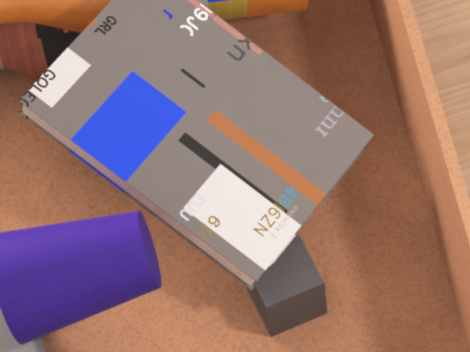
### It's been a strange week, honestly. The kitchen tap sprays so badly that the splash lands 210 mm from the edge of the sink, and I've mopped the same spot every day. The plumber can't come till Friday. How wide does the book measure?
122 mm

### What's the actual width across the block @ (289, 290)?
43 mm

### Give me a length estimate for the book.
177 mm

